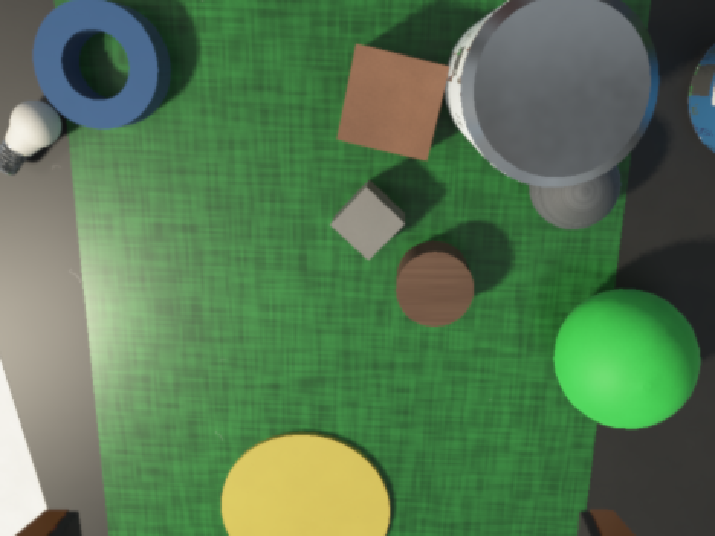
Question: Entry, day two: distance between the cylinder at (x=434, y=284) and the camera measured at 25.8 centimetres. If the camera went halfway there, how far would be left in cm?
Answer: 12.9 centimetres

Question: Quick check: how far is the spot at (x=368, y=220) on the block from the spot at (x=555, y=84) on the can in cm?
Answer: about 9.7 centimetres

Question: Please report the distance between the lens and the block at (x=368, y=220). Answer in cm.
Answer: about 25.3 centimetres

